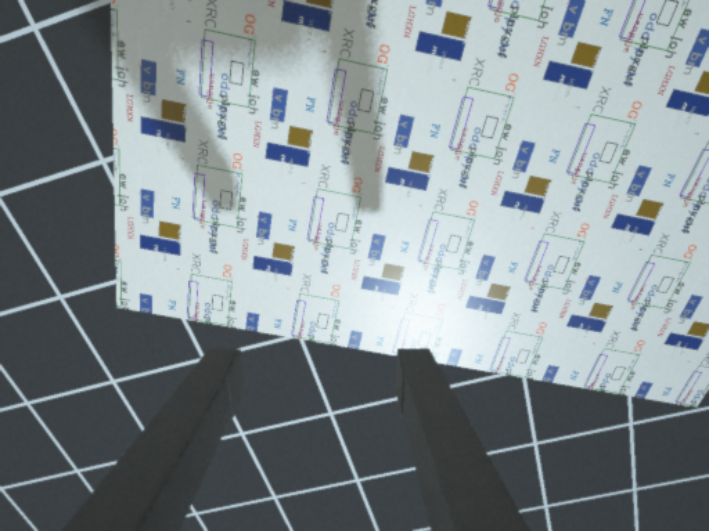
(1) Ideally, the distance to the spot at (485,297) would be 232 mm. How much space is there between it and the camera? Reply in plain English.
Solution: About 198 mm.
